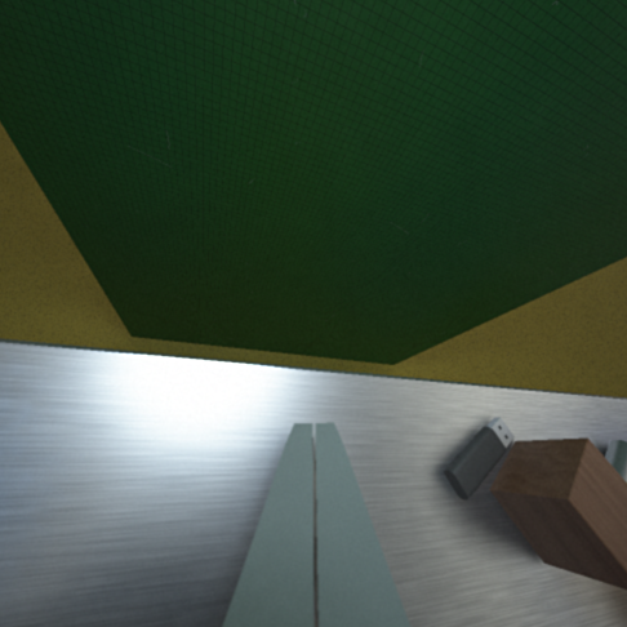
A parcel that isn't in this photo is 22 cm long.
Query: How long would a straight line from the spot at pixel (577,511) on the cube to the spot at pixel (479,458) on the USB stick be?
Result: 3.6 cm
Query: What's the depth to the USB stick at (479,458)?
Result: 14.1 cm
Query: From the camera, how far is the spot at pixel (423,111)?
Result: 27.5 cm
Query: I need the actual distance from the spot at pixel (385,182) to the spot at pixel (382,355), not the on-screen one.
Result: 76.2 cm
